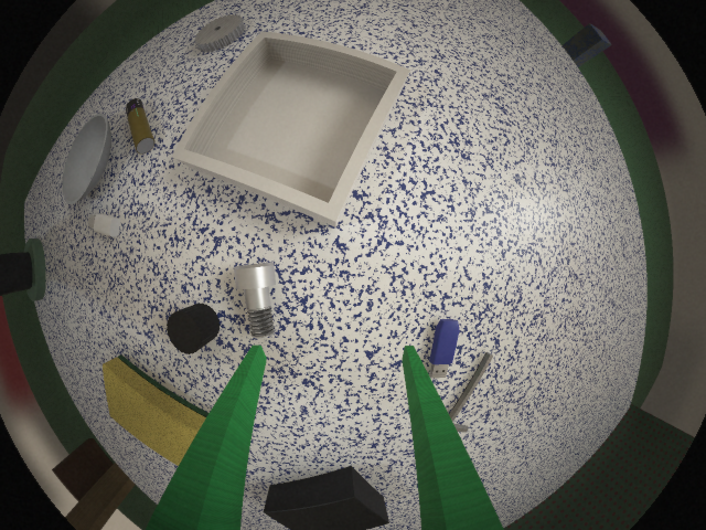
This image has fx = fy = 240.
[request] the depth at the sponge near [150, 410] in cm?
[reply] 11.6 cm.
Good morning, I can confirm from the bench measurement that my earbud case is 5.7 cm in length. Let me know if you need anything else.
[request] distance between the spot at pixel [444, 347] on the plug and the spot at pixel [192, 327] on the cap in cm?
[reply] 16.4 cm.
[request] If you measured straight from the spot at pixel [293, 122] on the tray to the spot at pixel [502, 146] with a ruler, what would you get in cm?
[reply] 16.5 cm.
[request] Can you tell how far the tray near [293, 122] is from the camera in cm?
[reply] 13.9 cm.
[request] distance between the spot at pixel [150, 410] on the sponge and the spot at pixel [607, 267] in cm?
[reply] 49.1 cm.
